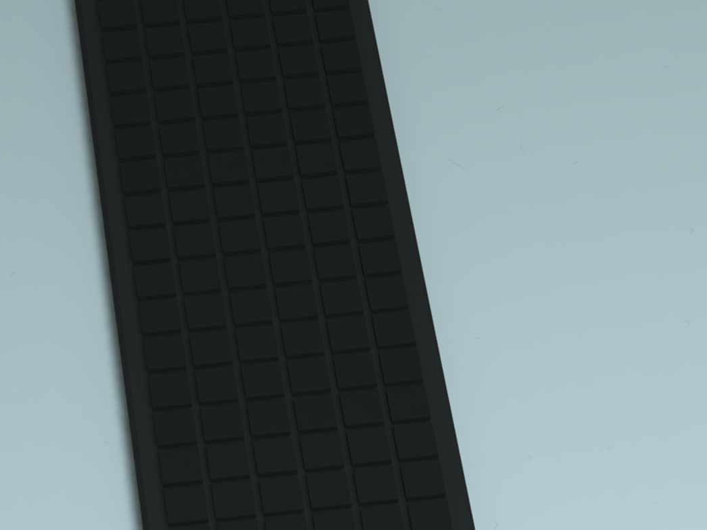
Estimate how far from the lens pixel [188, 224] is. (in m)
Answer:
1.43
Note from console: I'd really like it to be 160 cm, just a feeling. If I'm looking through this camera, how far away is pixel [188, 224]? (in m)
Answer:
1.43
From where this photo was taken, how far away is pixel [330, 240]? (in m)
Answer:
1.42
